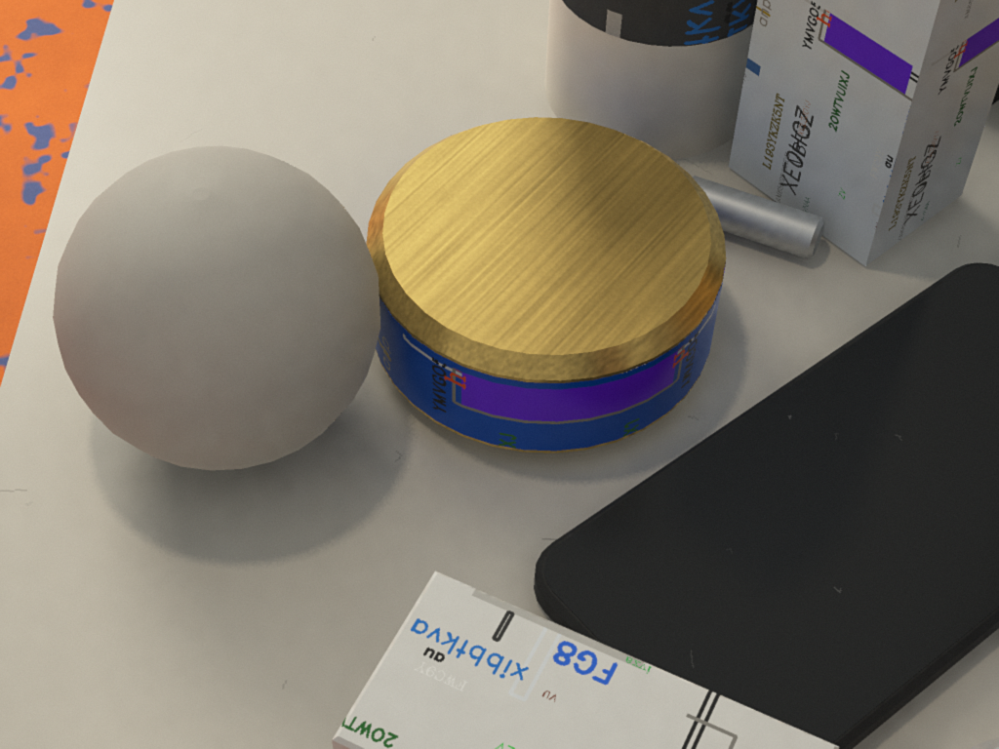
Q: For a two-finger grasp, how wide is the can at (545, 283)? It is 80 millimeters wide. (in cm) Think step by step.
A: Physical size ≈ 8.0 cm (as stated)
No estimate is needed, so the answer is 8.0 cm.
